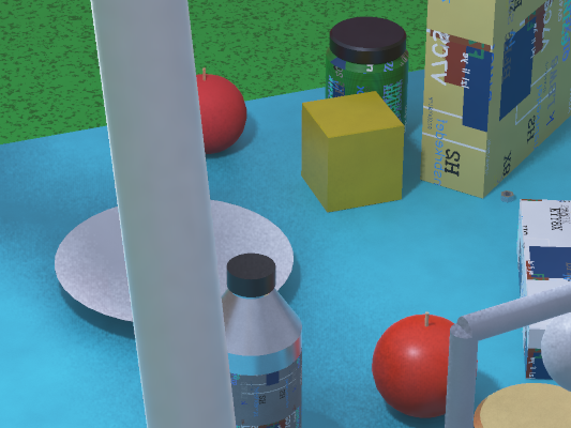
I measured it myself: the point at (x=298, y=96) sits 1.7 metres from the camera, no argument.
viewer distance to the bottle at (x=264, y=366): 1.209 metres.
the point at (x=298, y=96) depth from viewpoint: 1.7 metres.
